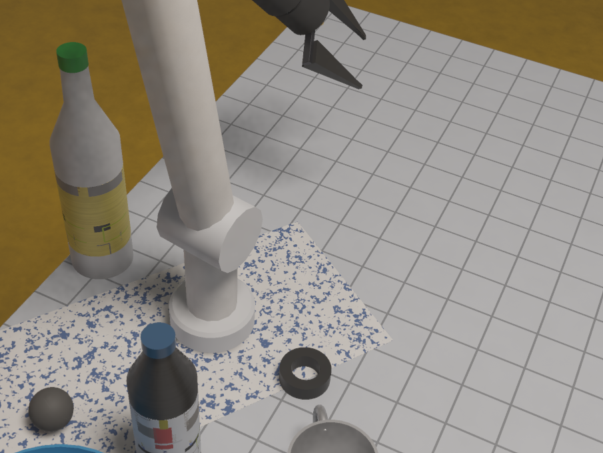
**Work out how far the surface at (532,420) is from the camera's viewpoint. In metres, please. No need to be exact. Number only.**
0.96

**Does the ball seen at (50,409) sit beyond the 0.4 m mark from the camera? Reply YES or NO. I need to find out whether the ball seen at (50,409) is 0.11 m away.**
YES.

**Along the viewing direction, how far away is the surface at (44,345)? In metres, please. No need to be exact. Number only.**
1

